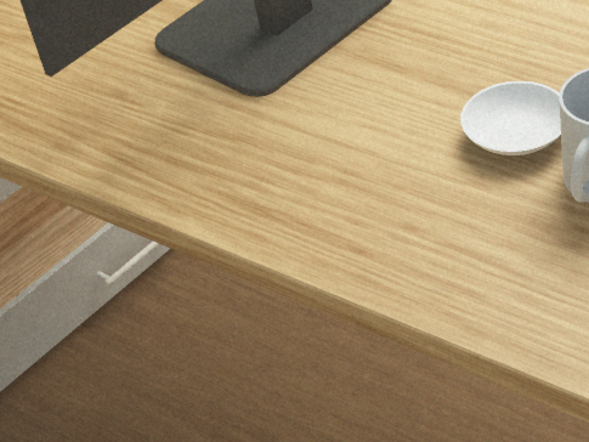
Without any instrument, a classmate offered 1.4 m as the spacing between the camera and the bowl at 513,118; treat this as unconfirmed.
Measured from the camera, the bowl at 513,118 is 1.5 m away.
